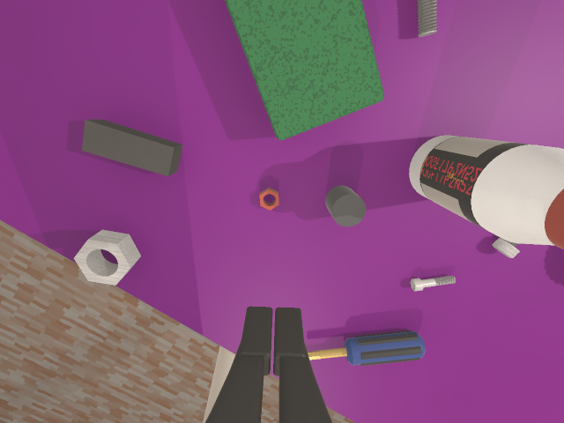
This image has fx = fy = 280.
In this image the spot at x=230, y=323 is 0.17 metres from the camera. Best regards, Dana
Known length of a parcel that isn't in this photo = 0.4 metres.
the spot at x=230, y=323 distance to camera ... 0.17 metres.
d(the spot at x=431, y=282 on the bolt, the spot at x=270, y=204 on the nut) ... 0.1 metres.
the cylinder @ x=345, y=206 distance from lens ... 0.13 metres.
